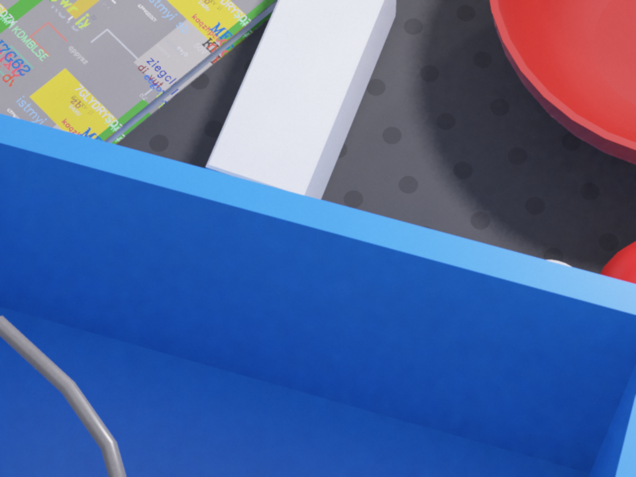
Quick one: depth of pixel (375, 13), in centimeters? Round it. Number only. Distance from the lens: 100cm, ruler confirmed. 100
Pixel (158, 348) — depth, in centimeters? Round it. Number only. 98
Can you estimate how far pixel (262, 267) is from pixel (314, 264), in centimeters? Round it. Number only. 3
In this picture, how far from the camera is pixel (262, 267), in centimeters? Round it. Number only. 83
